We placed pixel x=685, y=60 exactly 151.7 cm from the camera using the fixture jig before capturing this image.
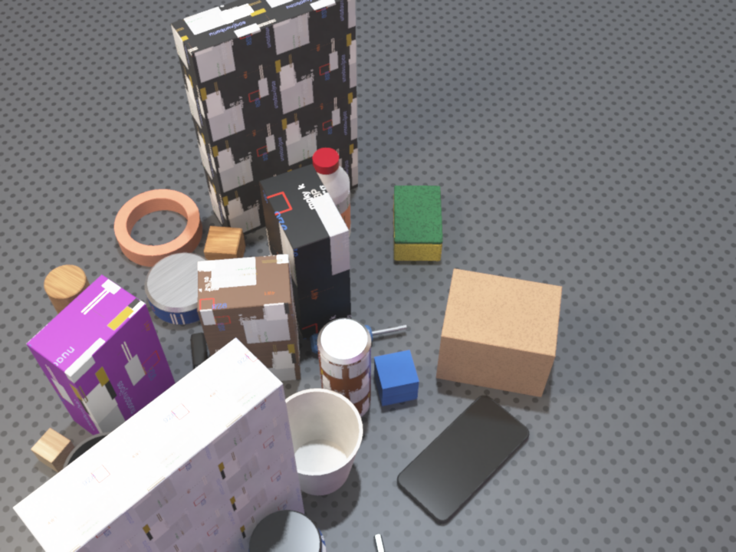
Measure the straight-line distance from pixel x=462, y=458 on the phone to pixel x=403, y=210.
37.1 cm
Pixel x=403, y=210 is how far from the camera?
126.5 cm
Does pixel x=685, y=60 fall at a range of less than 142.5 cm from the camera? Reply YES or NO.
NO
